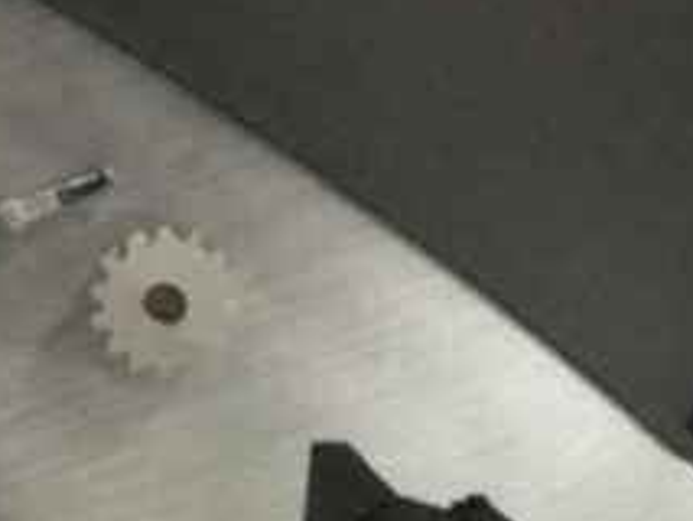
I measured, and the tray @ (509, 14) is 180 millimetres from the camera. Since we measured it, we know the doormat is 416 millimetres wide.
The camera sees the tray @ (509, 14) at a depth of 180 millimetres.
